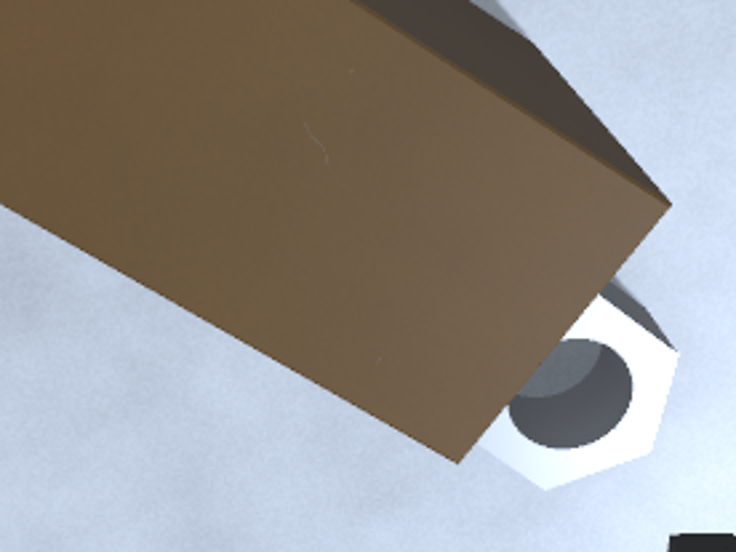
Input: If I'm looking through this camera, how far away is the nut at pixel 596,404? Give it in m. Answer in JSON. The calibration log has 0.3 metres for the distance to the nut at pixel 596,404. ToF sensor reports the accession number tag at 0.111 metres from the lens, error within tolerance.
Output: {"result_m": 0.3}
